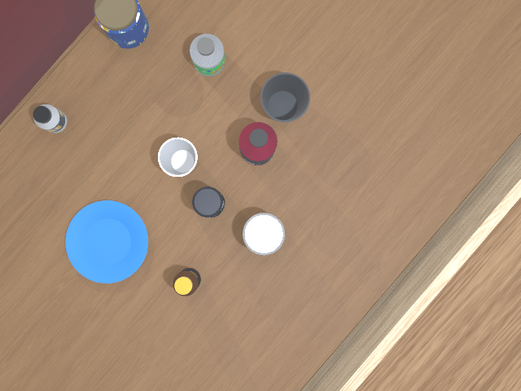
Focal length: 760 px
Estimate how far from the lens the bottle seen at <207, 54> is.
about 1.32 m
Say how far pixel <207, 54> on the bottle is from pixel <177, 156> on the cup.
about 0.21 m
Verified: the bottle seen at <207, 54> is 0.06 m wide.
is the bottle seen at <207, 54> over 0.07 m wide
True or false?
false
